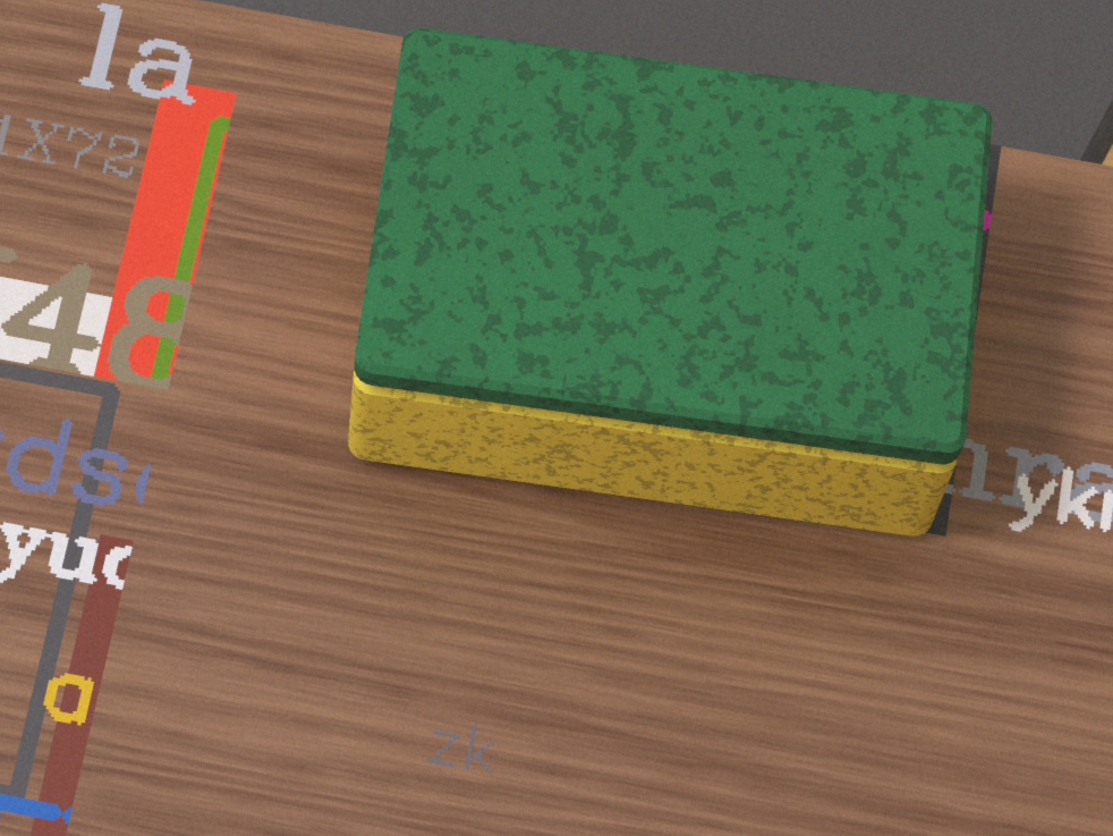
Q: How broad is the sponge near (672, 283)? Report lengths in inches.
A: 3.3 in
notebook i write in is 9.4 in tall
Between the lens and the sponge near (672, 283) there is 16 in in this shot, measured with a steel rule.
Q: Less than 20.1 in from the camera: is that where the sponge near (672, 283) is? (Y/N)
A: Y
